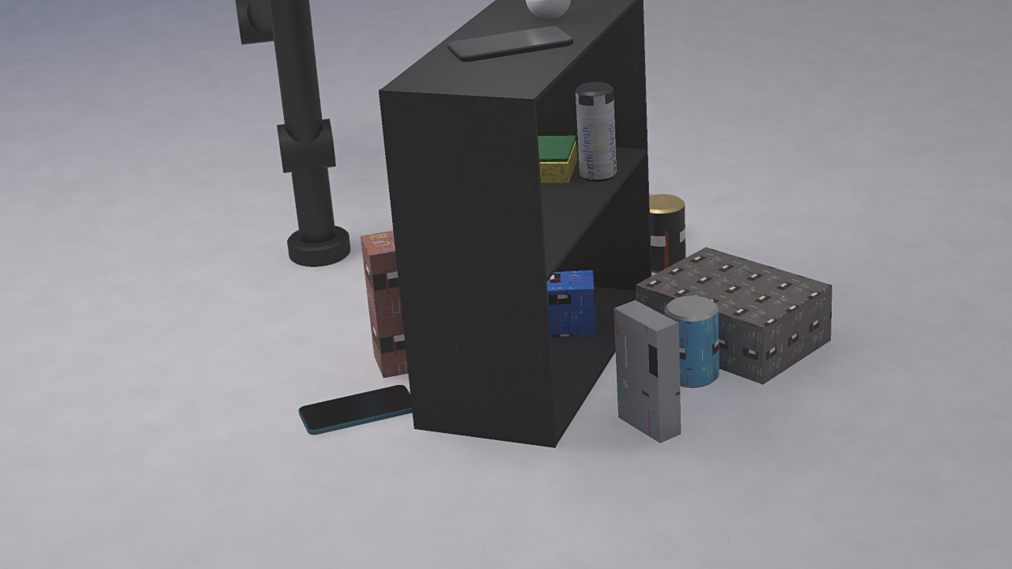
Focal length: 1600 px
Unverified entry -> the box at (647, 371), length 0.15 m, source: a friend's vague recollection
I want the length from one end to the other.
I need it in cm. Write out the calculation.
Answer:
Depth ≈ 208.5 cm
Edge pixels: (645, 306), (651, 437)
Span in the image = sqrt((651 - 645)^2 + (437 - 306)^2) = 131 px
Real span = depth * span in the image / focal length = 208.5 * 131 / 1600 = 17.1 cm
